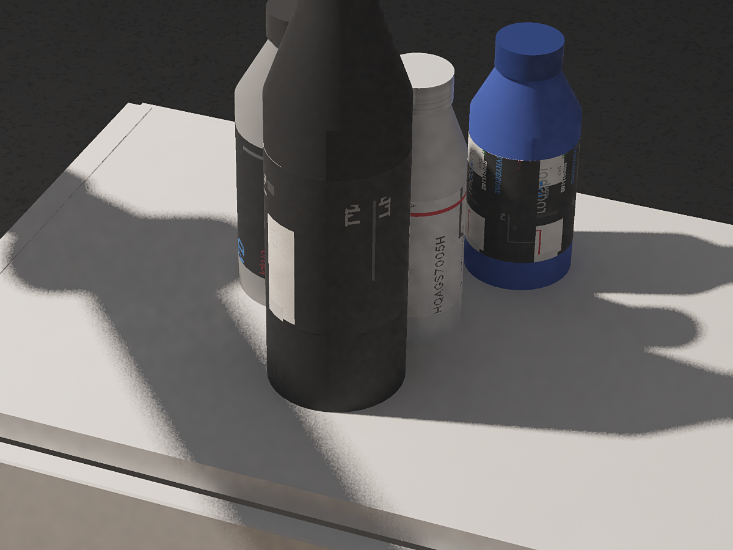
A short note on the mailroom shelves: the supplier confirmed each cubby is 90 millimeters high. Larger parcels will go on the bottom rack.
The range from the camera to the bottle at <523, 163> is 989 millimeters.
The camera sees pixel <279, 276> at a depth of 925 millimeters.
